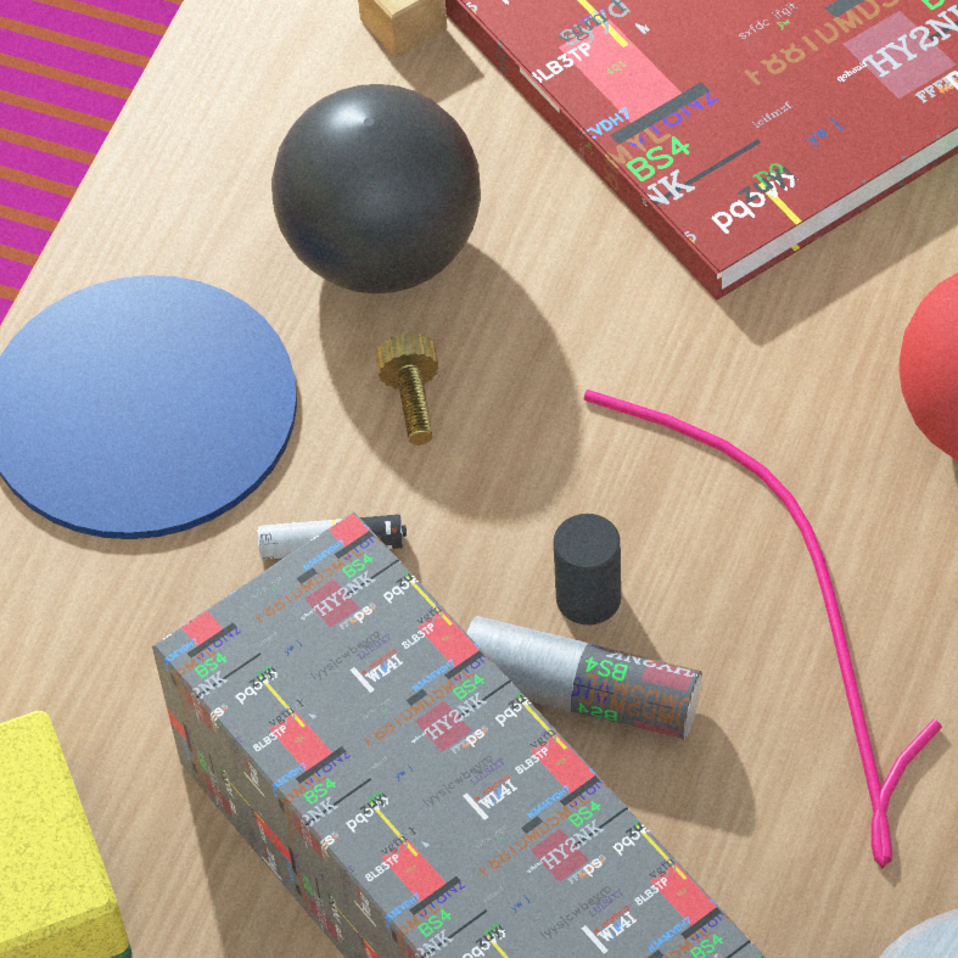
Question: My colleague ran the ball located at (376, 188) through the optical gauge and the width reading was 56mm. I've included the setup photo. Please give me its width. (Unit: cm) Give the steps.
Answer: True size ≈ 5.6 cm (as stated)
Answer: 5.6 cm
